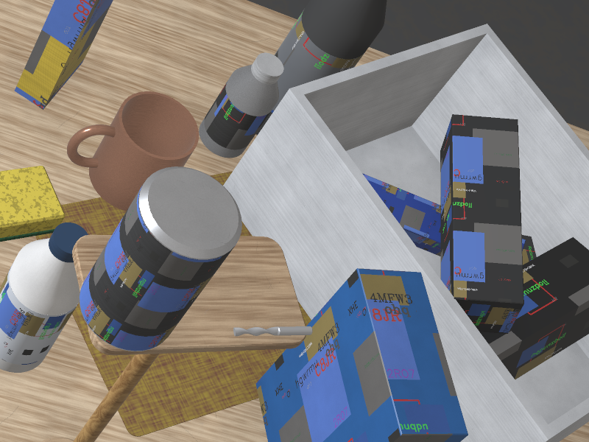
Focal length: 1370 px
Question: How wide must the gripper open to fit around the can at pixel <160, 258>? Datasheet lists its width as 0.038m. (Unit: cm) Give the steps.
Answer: True span ≈ 3.8 cm (your figure)
So the width is 3.8 cm.
